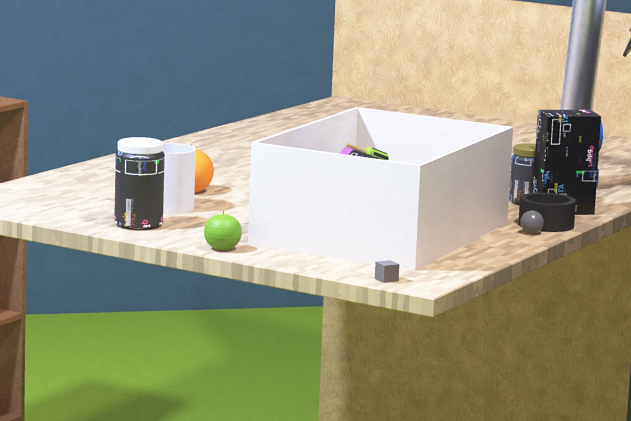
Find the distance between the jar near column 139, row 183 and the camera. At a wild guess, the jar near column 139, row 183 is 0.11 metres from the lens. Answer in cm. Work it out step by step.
Physical span ~ 15.3 cm
Edge pixels: (138, 229), (140, 137)
Span in pixels = sqrt((140 - 138)**2 + (229 - 137)**2) = 92 px
Focal length ~ 2260 px
Depth = focal length * physical span / span in pixels = 2260 * 15.3 / 92 = 375.8 cm
